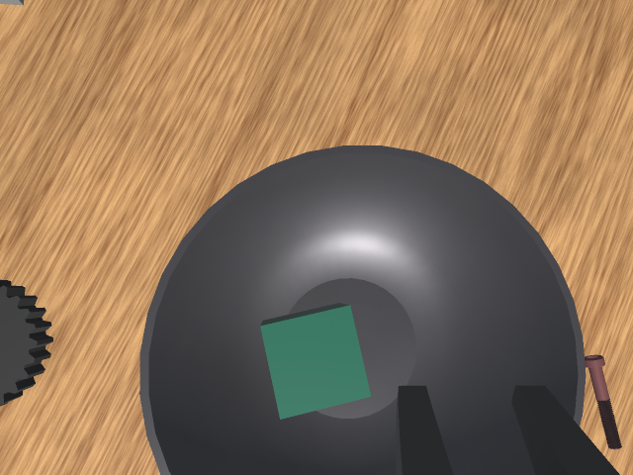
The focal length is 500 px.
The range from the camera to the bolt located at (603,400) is 24 cm.
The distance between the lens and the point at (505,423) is 21 cm.
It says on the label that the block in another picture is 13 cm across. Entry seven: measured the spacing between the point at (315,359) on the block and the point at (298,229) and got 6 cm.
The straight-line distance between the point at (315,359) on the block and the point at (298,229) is 6 cm.
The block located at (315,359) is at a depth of 20 cm.
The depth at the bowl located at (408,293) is 24 cm.
